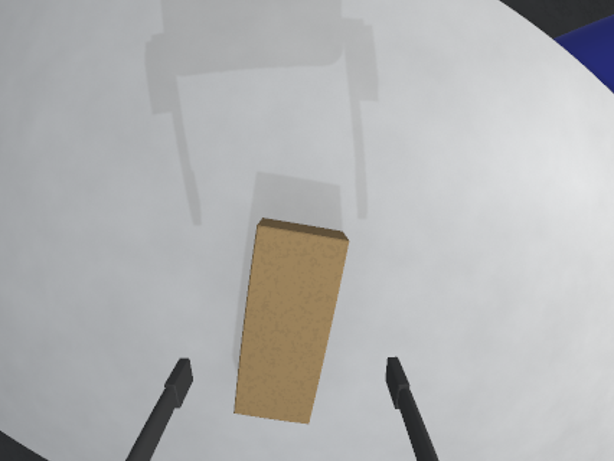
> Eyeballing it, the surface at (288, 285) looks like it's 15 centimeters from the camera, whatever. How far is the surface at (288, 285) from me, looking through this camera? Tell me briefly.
Roughly 19.2 centimeters.
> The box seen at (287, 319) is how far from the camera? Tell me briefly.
Maybe 19.5 centimeters.
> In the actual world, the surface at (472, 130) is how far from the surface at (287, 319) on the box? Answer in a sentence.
My estimate is 16.2 centimeters.
